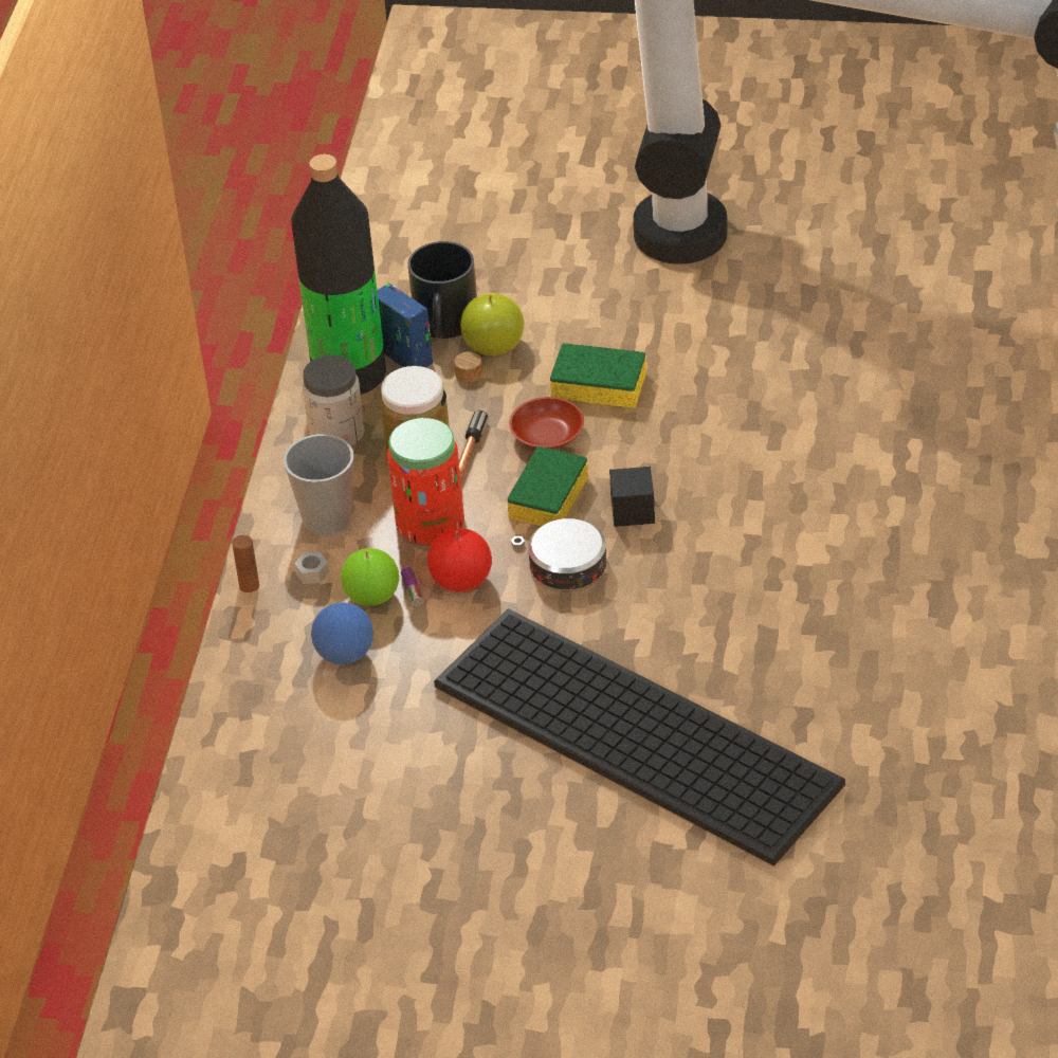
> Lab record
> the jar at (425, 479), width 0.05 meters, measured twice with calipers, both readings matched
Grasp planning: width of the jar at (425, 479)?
0.05 meters.
